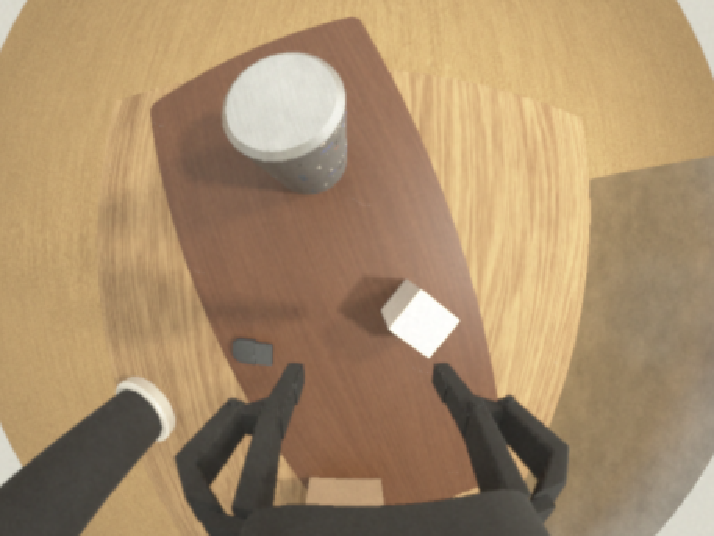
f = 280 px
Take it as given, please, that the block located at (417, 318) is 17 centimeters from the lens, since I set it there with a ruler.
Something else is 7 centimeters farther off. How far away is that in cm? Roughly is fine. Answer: 24 centimeters
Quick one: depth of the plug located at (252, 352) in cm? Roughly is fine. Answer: 21 centimeters
